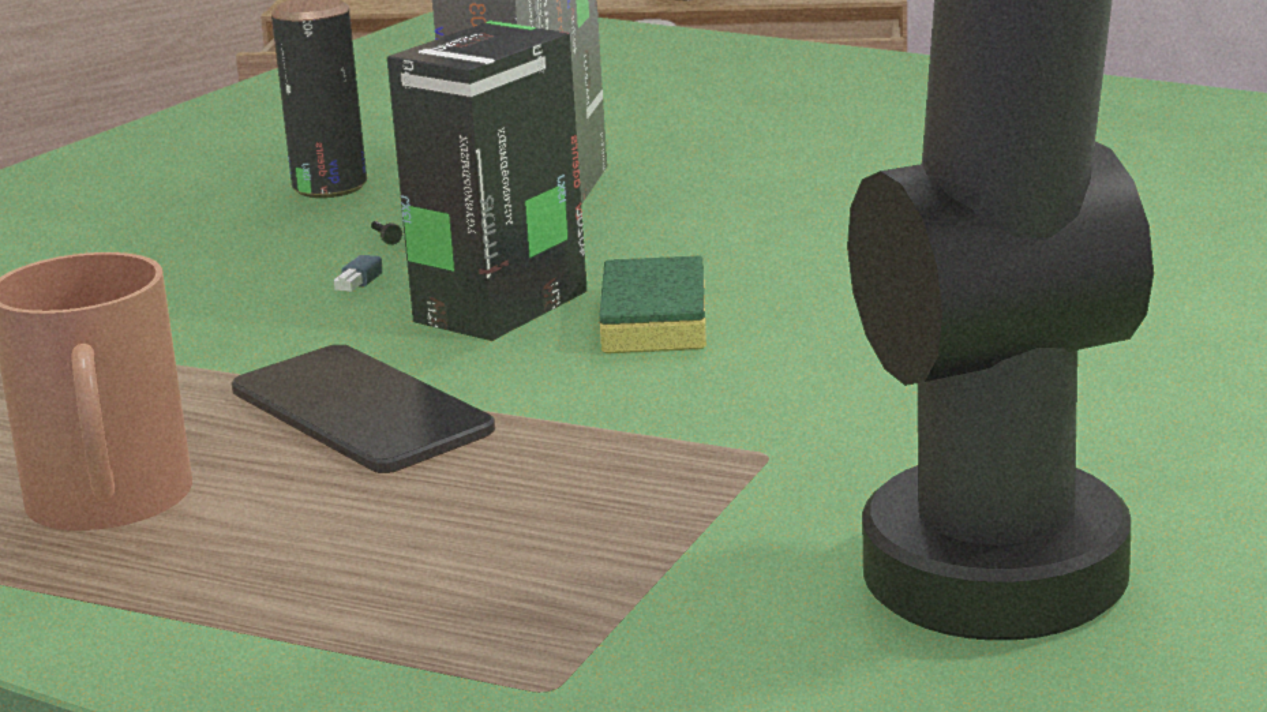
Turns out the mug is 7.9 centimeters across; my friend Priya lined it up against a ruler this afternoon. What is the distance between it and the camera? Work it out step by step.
Real size = 7.9 cm (as stated)
Endpoints: (7, 405), (176, 377)
Apparent size = sqrt((176 - 7)**2 + (405 - 377)**2) = 171 px
Focal length ~ 2150 px
Distance from the camera = focal length * real size / apparent size = 2150 * 7.9 / 171 = 99.3 cm
